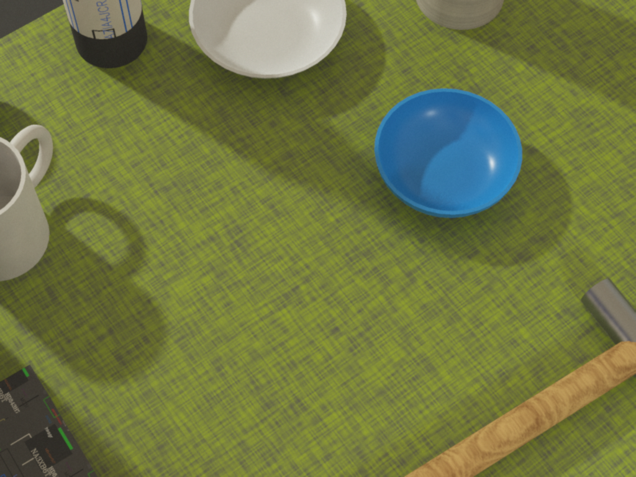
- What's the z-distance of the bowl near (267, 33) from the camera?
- Close to 40.9 inches.
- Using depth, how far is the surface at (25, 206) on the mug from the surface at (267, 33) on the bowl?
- That's roughly 10.6 inches.
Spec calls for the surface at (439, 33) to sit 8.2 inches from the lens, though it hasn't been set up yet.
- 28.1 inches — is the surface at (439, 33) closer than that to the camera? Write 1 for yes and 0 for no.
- 0
